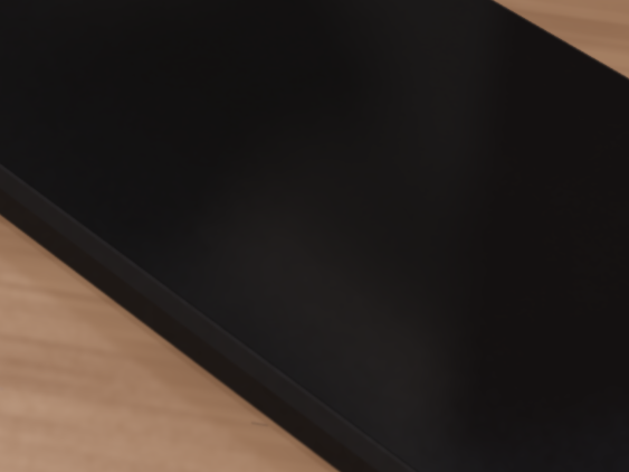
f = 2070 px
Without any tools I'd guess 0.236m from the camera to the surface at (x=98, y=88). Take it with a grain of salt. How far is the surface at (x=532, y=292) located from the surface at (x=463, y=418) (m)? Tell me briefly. Somewhere around 0.022m.
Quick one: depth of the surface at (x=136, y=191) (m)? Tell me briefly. It's 0.261m away.
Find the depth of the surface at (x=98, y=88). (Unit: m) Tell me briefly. I'd say 0.274m.
